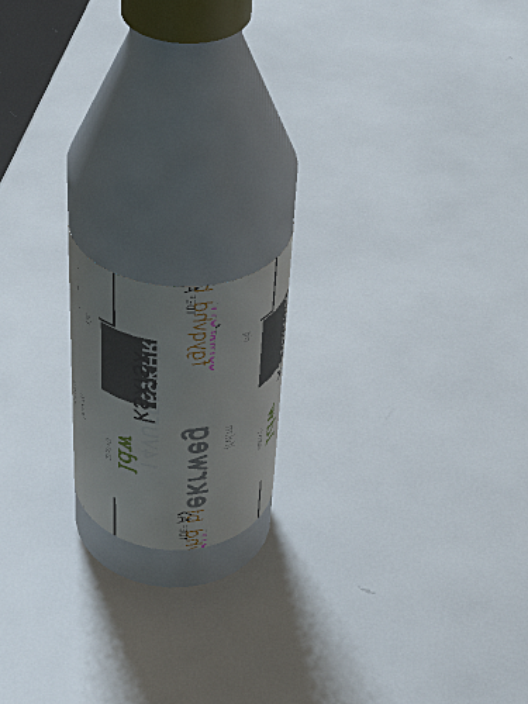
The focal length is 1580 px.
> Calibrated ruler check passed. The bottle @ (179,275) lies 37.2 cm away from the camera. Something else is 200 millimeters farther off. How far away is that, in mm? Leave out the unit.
572
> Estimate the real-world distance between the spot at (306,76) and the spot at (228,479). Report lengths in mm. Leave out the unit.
283
